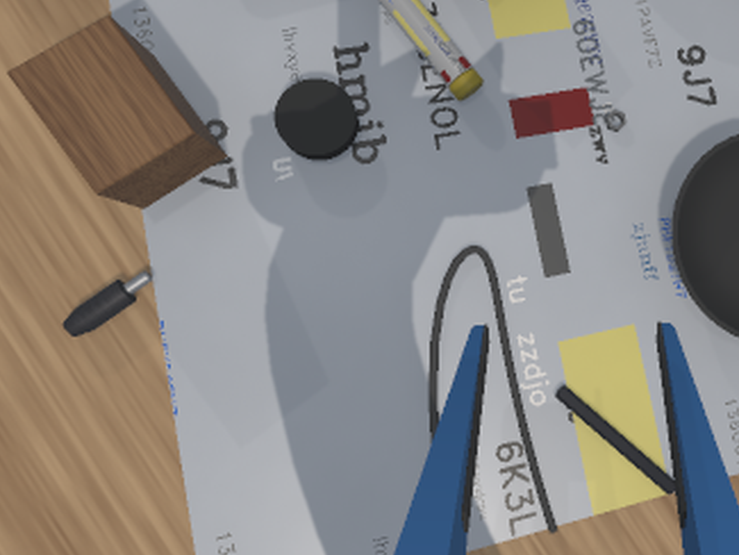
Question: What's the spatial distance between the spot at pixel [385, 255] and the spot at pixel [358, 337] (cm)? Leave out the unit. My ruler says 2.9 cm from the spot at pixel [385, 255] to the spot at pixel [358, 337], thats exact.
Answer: 2.9

